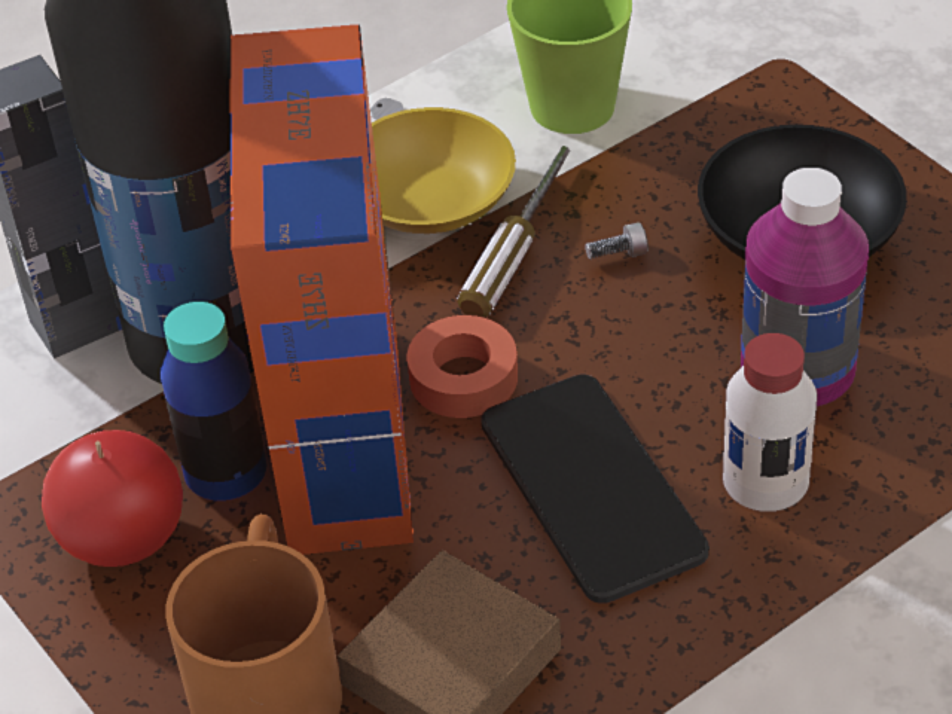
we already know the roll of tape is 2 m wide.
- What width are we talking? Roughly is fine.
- 2 m can't be right. It looks like about 2 in.
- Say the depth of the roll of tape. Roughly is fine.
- 47 in
